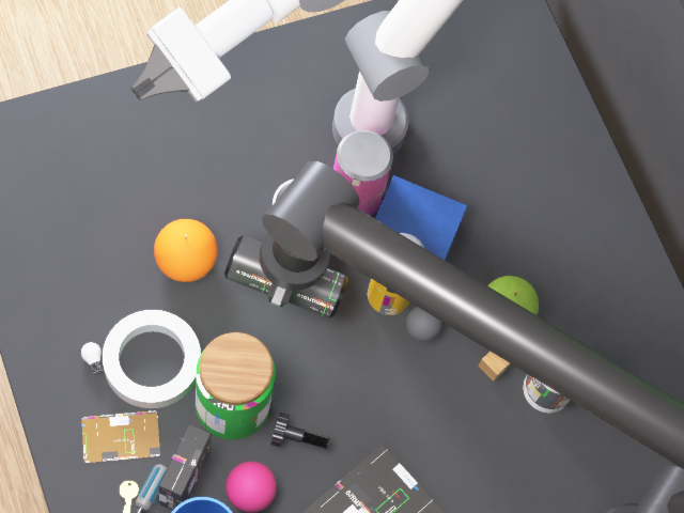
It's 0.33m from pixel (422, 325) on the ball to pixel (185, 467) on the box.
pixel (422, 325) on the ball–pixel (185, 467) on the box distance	0.33m
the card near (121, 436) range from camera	1.72m
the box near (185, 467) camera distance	1.63m
